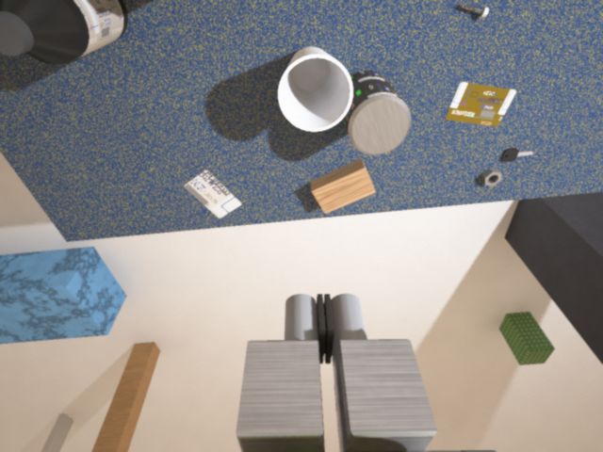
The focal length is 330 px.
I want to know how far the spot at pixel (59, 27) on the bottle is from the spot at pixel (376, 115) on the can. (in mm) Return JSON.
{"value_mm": 315}
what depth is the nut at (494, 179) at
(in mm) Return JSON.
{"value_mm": 558}
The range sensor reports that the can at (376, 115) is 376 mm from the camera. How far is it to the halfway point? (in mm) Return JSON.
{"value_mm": 188}
